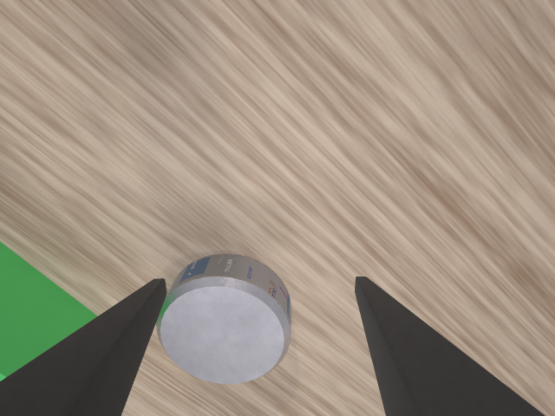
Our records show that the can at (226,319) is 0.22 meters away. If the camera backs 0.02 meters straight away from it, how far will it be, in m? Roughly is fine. 0.24 meters
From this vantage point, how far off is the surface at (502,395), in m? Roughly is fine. 0.09 meters
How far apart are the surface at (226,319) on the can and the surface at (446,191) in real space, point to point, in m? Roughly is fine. 0.15 meters
